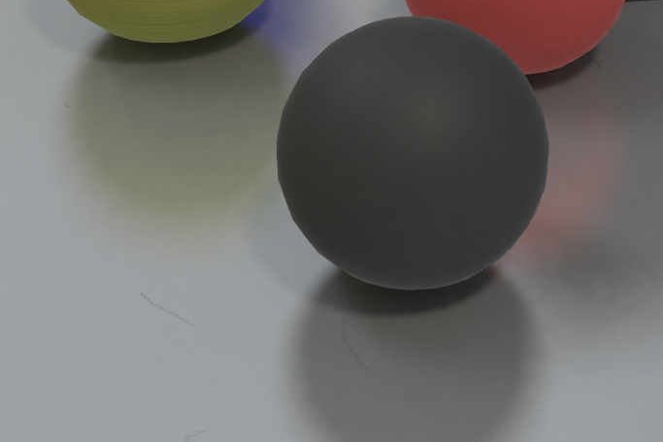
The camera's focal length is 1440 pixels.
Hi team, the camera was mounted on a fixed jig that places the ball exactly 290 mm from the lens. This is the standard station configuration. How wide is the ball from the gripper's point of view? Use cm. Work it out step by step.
Distance = 29.0 cm (from the question)
Edge pixels: (277, 153), (547, 153)
Size in pixels = 547 - 277 = 270 px
Physical size = distance · size in pixels / focal length = 29.0 · 270 / 1440 = 5.4 cm
